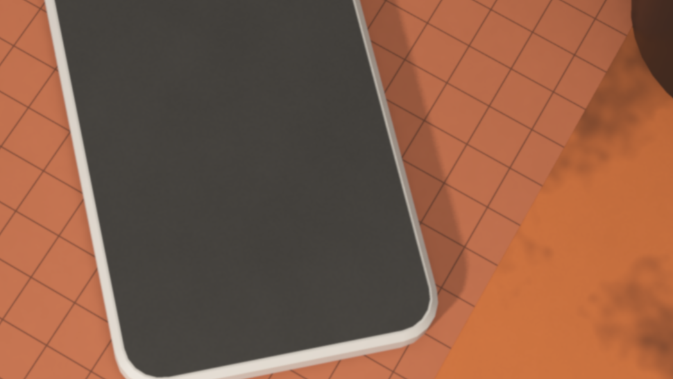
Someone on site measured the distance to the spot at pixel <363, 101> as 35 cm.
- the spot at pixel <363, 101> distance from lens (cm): 35
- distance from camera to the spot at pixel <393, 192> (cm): 34
